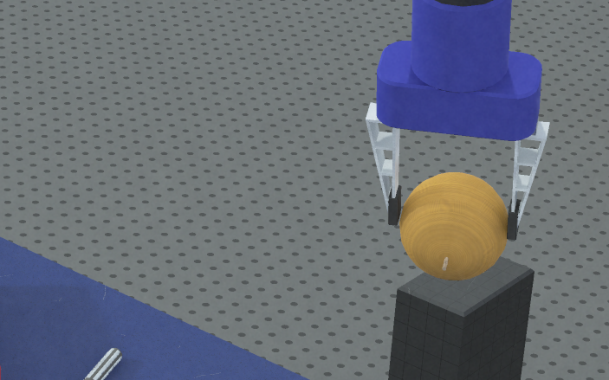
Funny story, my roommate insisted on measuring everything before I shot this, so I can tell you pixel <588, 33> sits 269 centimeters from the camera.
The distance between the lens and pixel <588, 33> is 269 centimeters.
